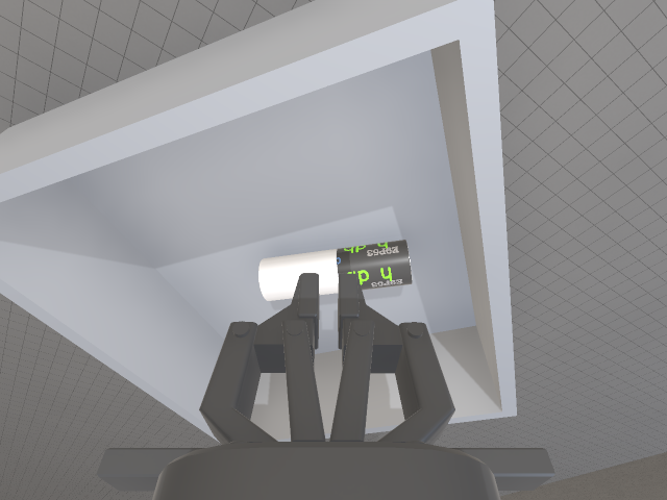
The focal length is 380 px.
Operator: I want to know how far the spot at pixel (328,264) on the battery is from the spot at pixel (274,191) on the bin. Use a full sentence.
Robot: The segment joining the spot at pixel (328,264) on the battery and the spot at pixel (274,191) on the bin has a length of 0.04 m.
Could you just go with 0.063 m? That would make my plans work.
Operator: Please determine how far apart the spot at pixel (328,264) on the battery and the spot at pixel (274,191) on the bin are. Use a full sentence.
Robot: The spot at pixel (328,264) on the battery and the spot at pixel (274,191) on the bin are 0.04 m apart.
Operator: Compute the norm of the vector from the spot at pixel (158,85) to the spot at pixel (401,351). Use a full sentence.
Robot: Between the spot at pixel (158,85) and the spot at pixel (401,351), the distance is 0.102 m.
